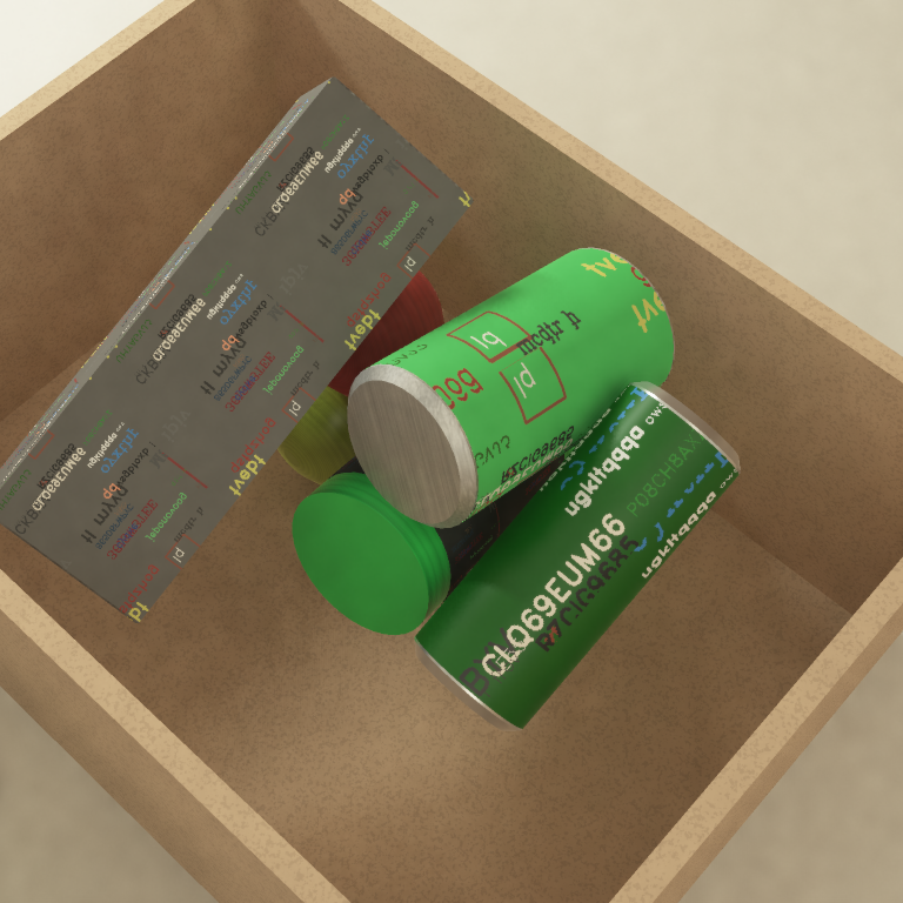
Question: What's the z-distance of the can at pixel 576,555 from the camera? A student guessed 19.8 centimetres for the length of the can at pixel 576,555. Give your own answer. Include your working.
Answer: Actual size ≈ 13.3 cm
Opposite edges: (456, 696), (695, 415)
Size in the image = sqrt((695 - 456)^2 + (696 - 415)^2) = 369 px
Focal length ≈ 1540 px
Depth = focal length * actual size / size in the image = 1540 * 13.3 / 369 = 55.5 cm
